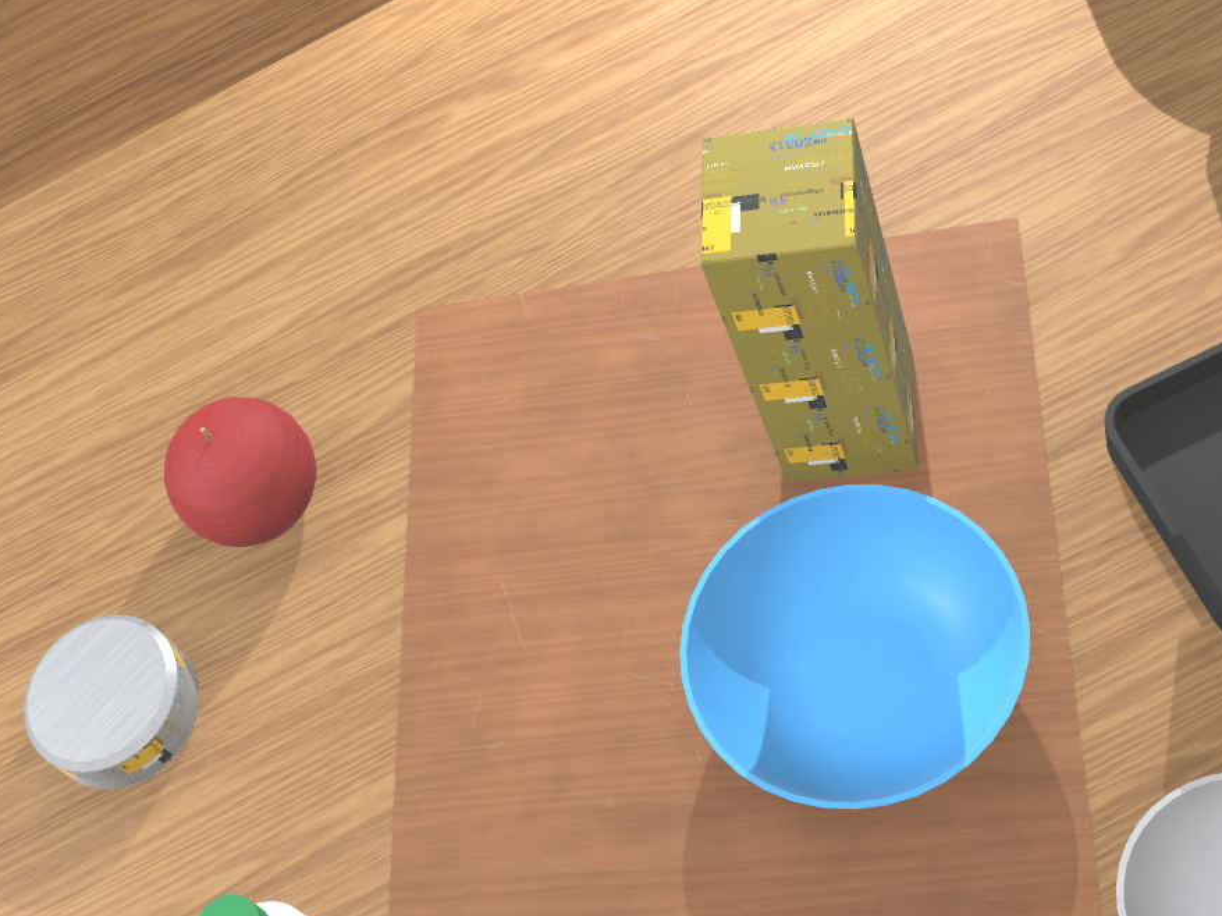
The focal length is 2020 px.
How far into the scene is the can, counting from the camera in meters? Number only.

1.014

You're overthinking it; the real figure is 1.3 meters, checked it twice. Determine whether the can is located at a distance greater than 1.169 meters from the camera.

Yes.

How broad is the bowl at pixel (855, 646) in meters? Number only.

0.2

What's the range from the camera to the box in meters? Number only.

1.097

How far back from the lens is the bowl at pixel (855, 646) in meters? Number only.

1.218

